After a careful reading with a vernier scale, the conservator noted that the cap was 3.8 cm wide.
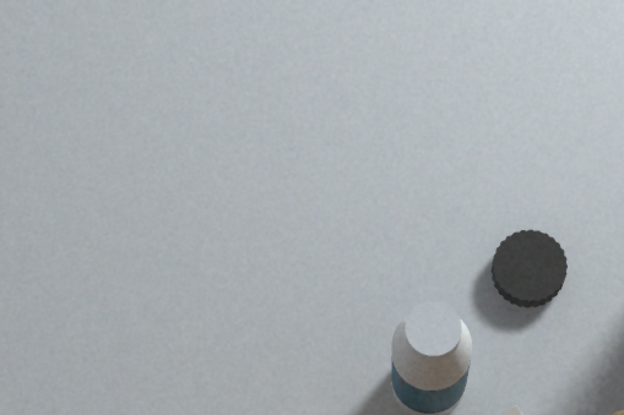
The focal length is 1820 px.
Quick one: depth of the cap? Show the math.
True size ≈ 3.8 cm (your figure)
Endpoints: (494, 257), (563, 280)
Size in the image = √((563 − 494)² + (280 − 257)²) = 73 px
Distance from the camera = focal length × true size / size in the image = 1820 × 3.8 / 73 = 94.7 cm
